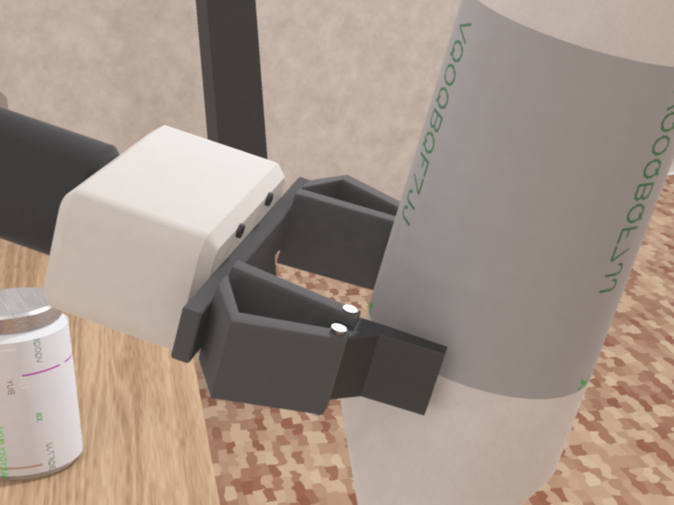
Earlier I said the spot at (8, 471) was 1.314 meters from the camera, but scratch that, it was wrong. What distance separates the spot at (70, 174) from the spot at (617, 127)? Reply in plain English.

Measured point to point, the spot at (70, 174) and the spot at (617, 127) are 0.179 meters apart.

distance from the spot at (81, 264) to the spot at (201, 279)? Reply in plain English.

The straight-line distance between the spot at (81, 264) and the spot at (201, 279) is 0.039 meters.

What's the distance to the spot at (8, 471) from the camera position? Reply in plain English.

In camera coordinates, the spot at (8, 471) has a depth of 1.115 meters.

